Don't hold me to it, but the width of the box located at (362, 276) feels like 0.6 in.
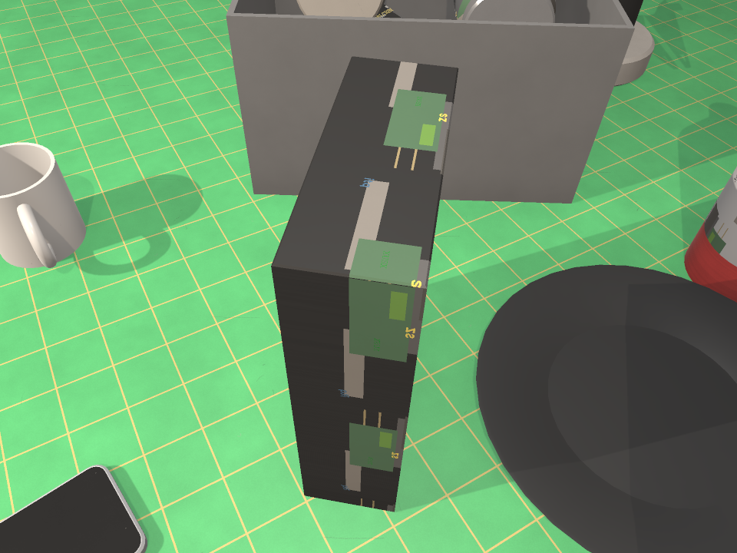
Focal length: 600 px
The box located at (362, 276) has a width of 2.2 in.
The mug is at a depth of 18.3 in.
